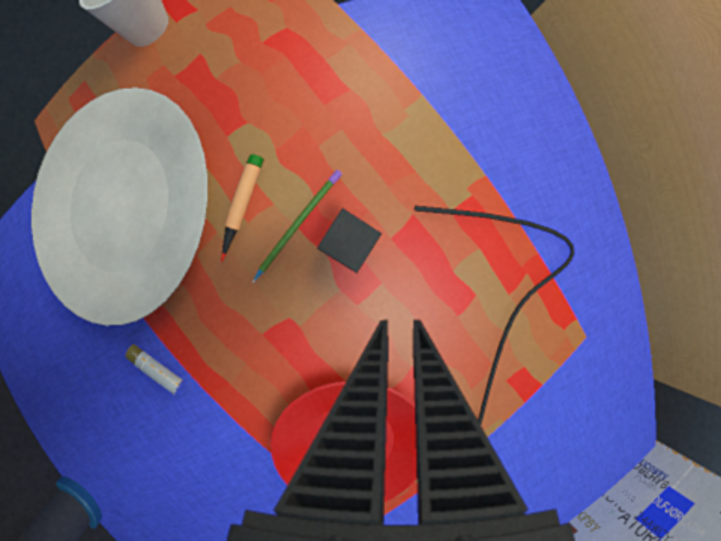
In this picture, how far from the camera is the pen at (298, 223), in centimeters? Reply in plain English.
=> The pen at (298, 223) sits about 30.1 cm away.
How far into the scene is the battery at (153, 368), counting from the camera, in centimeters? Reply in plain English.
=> Roughly 28.8 cm.
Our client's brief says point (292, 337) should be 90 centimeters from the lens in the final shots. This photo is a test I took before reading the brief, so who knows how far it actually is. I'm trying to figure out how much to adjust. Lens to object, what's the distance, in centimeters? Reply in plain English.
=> Estimated at 31.6 cm.
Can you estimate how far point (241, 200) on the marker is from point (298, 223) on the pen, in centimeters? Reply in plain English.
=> About 5.6 cm.
